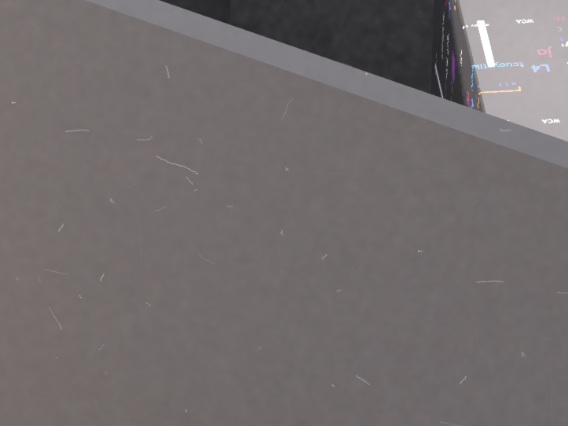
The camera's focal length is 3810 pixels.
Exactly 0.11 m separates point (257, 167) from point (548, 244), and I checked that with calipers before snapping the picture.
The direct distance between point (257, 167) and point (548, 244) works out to 0.11 m.
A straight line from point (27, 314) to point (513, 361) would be 0.2 m long.
